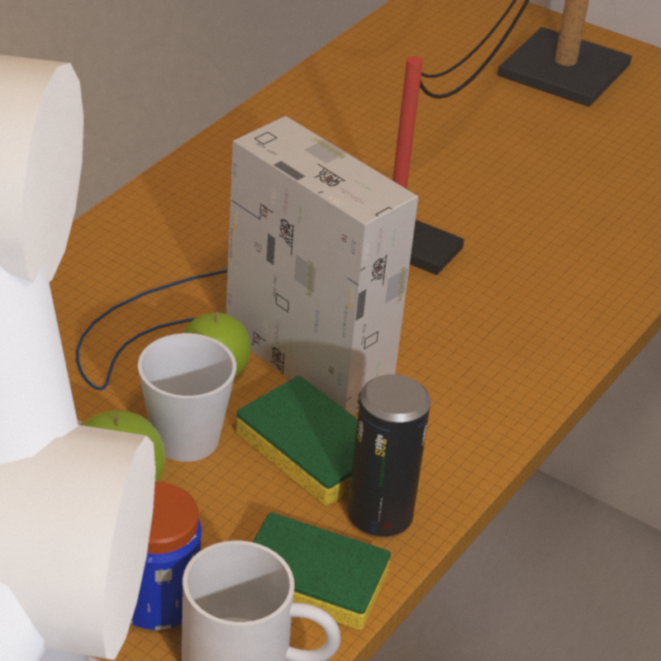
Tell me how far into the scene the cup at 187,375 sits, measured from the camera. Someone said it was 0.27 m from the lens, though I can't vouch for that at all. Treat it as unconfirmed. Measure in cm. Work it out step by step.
Physical span ≈ 7.2 cm
Opposite edges: (145, 405), (230, 388)
Span in pixels = √((230 - 145)² + (405 - 388)²) = 87 px
Focal length ≈ 1610 px
Depth = focal length × physical span / span in pixels = 1610 × 7.2 / 87 = 133.2 cm
